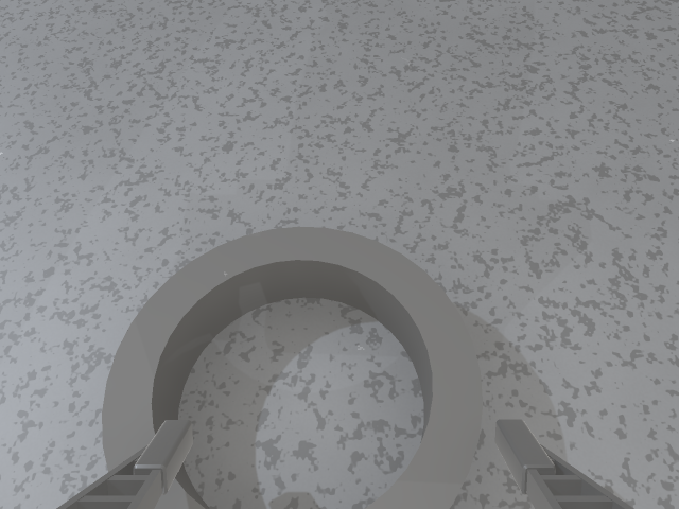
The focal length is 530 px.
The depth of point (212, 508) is 149 millimetres.
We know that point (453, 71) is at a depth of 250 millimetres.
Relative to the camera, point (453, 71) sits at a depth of 250 millimetres.
